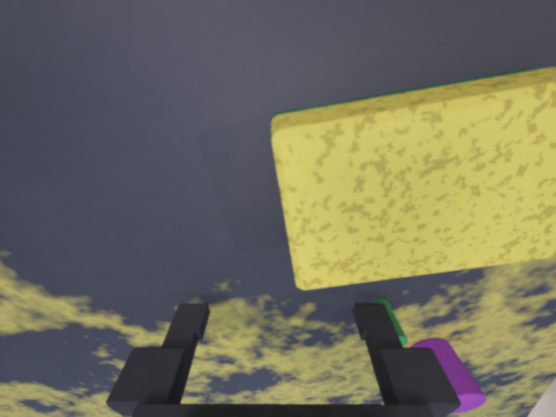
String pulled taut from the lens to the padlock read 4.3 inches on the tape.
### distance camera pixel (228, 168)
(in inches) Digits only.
3.6

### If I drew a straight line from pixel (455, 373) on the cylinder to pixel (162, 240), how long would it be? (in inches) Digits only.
8.3

